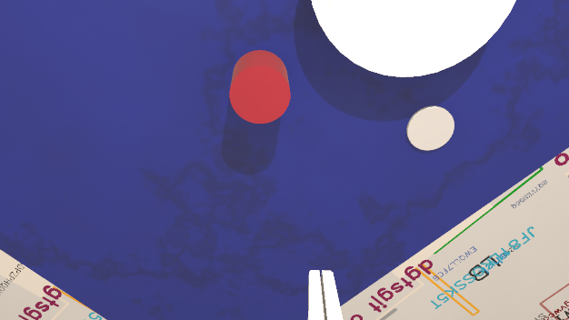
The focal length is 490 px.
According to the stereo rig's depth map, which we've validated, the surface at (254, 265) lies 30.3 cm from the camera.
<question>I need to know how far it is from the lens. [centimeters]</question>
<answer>No need to estimate: it's 30.3 cm.</answer>
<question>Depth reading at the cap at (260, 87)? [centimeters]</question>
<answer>22.2 cm.</answer>
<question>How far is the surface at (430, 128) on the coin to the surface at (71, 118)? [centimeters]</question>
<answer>I get 18.9 cm.</answer>
